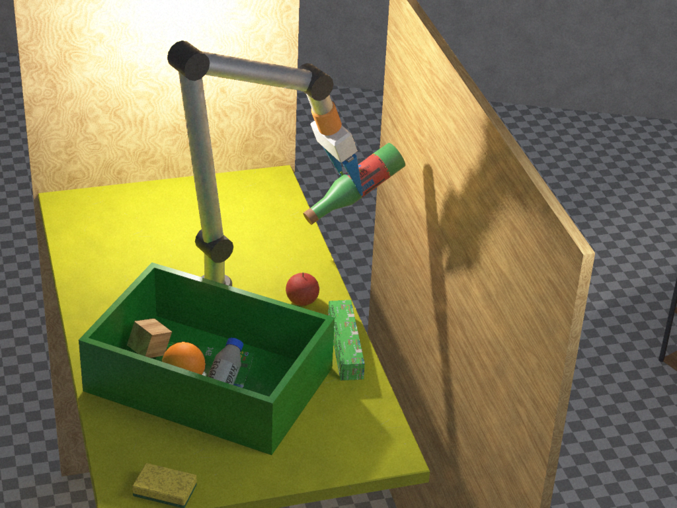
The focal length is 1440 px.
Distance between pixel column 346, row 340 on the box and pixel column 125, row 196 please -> 2.3 ft
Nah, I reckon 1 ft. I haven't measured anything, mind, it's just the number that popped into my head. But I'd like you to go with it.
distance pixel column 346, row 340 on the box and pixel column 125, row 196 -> 2.3 ft
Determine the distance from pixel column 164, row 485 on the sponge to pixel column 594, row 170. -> 9.3 ft
